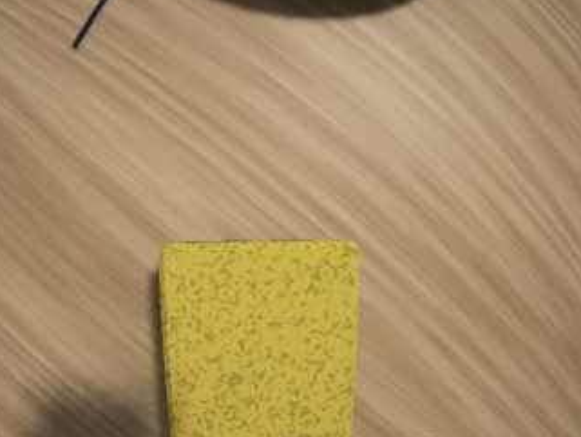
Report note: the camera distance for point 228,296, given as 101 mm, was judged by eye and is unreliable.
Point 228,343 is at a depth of 122 mm.
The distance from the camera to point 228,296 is 122 mm.
